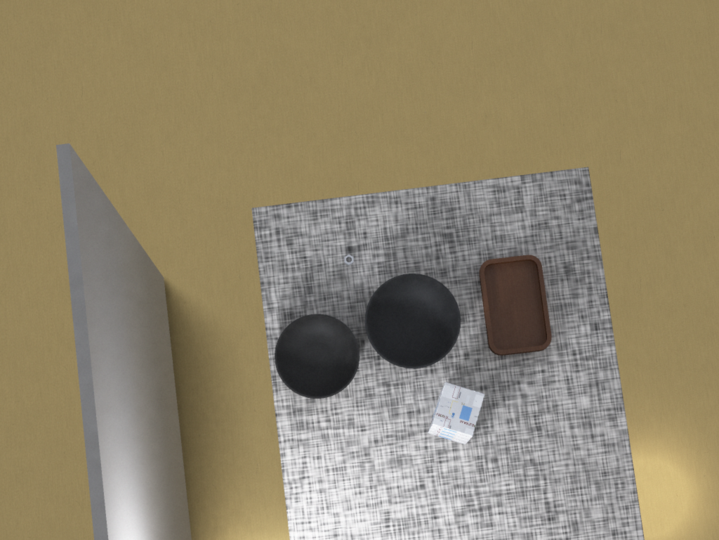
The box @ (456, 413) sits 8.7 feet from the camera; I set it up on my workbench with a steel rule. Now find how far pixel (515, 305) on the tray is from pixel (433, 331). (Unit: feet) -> Straight line: 0.5 feet.
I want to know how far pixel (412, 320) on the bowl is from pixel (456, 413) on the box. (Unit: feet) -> I get 0.9 feet.
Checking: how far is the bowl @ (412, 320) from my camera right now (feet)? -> That's 9.4 feet.
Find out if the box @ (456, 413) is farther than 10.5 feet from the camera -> no
